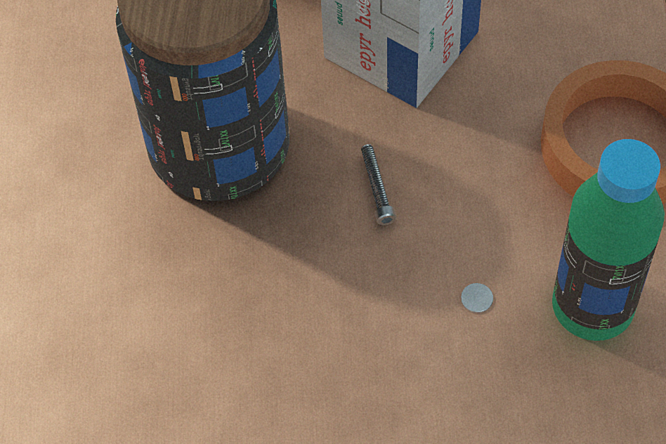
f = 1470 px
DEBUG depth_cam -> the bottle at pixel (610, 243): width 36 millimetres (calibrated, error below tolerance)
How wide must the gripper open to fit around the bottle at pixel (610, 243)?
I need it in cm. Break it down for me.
True size ≈ 3.6 cm (given)
So the width is 3.6 cm.
